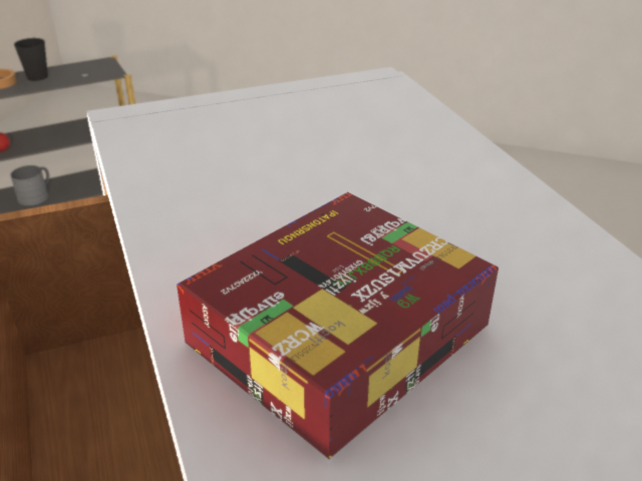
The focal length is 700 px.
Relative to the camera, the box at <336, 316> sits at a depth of 22.1 cm.
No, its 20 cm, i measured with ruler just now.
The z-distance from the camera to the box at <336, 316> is 20 cm.
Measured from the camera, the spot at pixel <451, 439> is 19.6 cm away.
